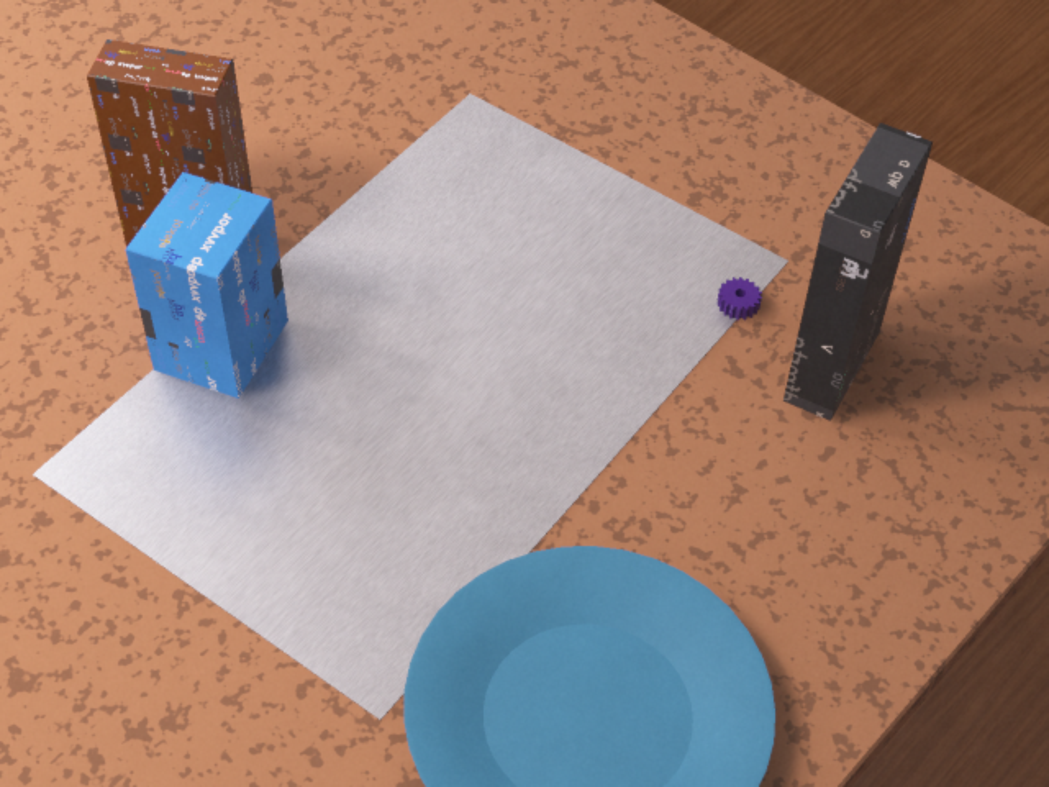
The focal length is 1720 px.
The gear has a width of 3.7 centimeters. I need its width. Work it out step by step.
Actual size = 3.7 cm (as stated)
No estimate is needed, so the answer is 3.7 cm.
